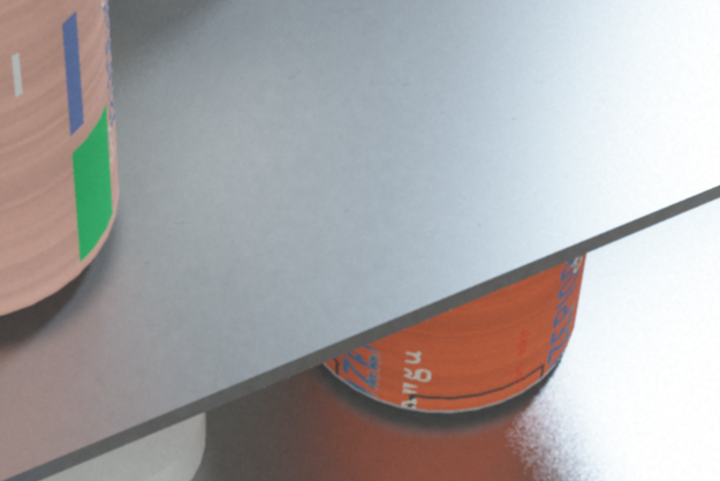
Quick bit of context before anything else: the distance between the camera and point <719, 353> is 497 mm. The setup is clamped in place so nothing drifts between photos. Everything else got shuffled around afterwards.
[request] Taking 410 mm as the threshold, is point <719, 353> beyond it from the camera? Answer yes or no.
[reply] yes
